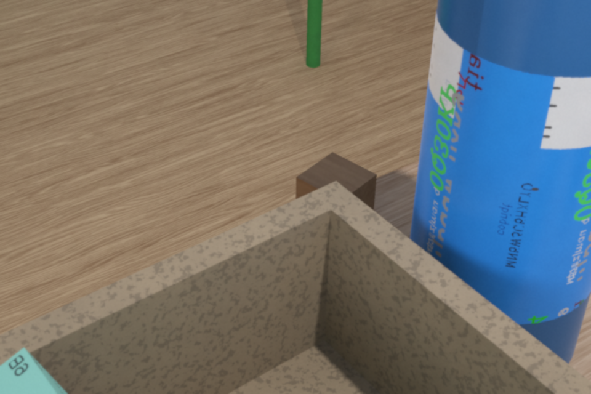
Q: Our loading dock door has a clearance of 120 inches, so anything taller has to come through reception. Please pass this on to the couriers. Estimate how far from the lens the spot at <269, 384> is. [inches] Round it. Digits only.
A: 16
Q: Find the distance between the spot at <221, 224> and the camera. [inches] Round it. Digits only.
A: 60
